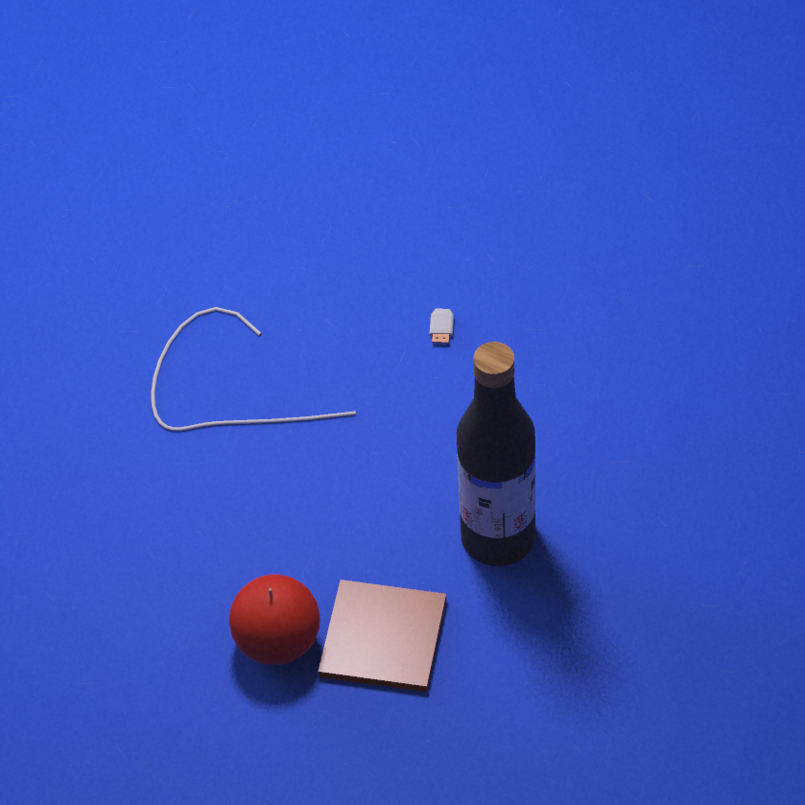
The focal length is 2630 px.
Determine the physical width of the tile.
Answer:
Somewhere near 0.08 meters.
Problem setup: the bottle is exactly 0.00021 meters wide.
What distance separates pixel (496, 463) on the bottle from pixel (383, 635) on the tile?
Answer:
roughly 0.17 meters
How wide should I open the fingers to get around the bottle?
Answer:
0.00021 meters can't be right. It looks like about 0.06 meters.
